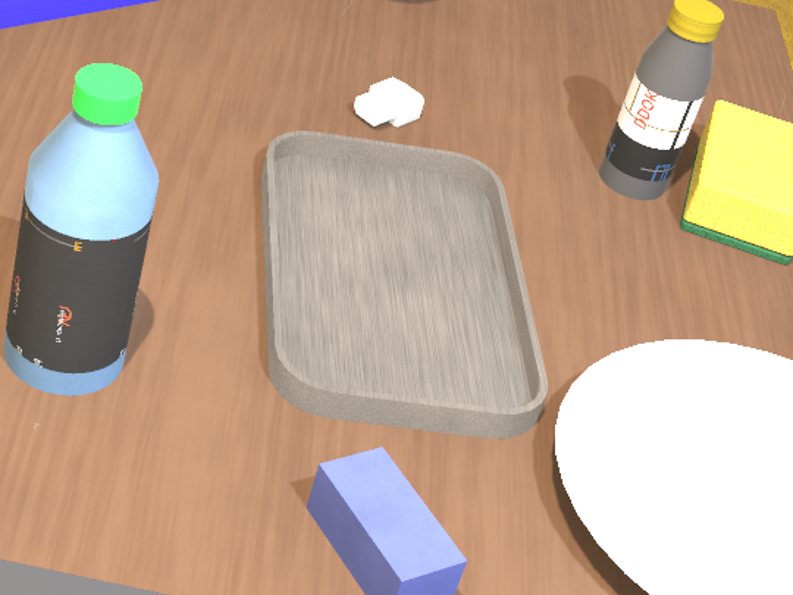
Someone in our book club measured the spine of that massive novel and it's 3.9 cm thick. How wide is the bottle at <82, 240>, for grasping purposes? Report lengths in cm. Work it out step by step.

Depth ≈ 80.7 cm
Opposite edges: (21, 219), (148, 238)
Size in the image = √((148 − 21)² + (238 − 219)²) = 128 px
Focal length ≈ 1740 px
Physical size = depth × size in the image ÷ focal length = 80.7 × 128 ÷ 1740 = 5.9 cm
